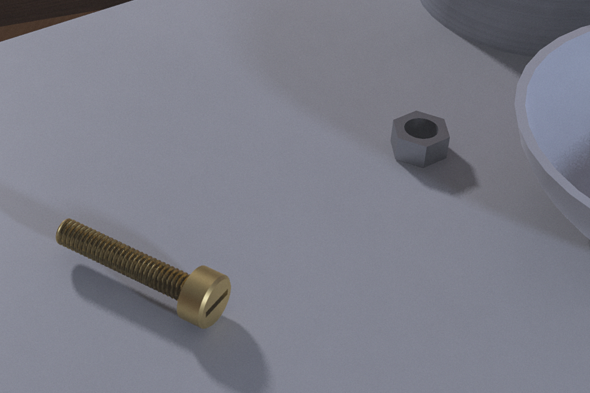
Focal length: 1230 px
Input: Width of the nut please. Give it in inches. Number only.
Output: 0.7
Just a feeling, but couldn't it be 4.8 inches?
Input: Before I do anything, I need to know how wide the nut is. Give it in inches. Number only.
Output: 0.7
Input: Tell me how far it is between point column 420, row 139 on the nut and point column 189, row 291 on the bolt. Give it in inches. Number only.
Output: 3.9
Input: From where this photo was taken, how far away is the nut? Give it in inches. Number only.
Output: 14.7
